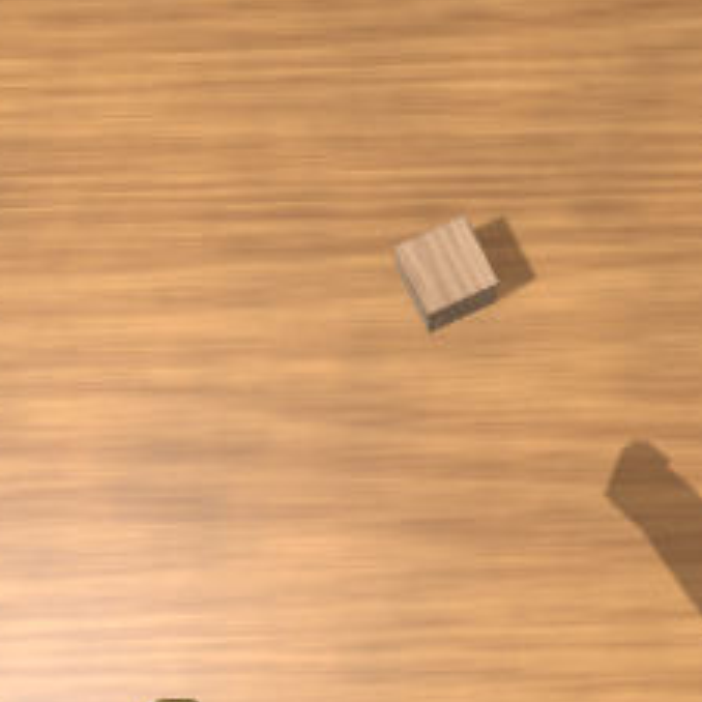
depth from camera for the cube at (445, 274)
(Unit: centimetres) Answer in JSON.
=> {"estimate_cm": 28.9}
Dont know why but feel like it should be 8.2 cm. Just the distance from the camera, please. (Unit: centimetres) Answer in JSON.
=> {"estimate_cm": 28.9}
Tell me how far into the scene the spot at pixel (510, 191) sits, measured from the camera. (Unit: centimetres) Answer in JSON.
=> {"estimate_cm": 32.3}
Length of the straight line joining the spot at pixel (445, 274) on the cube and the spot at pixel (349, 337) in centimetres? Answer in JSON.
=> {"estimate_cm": 4.9}
